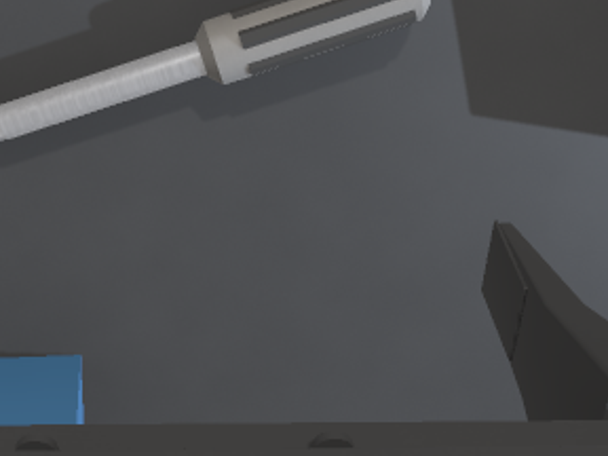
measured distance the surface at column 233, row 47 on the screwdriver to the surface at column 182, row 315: 8.3 centimeters
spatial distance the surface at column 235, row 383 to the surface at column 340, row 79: 9.4 centimeters
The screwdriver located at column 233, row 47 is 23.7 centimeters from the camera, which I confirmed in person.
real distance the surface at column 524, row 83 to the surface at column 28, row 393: 15.3 centimeters
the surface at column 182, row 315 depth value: 28.4 centimeters
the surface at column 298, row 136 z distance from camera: 26.7 centimeters
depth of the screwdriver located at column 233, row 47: 23.7 centimeters
